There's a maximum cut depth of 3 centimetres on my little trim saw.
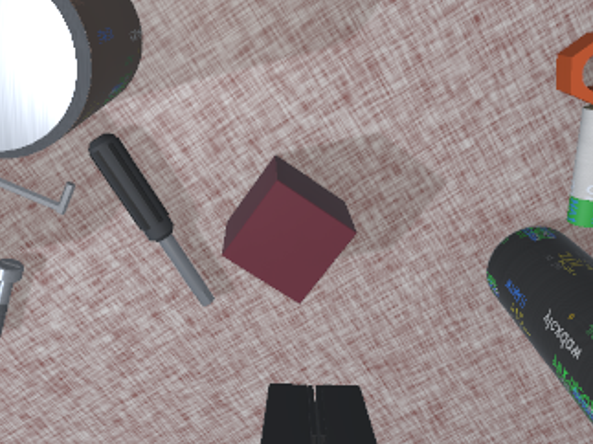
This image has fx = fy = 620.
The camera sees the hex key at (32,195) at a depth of 34 centimetres.
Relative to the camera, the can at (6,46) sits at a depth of 21 centimetres.
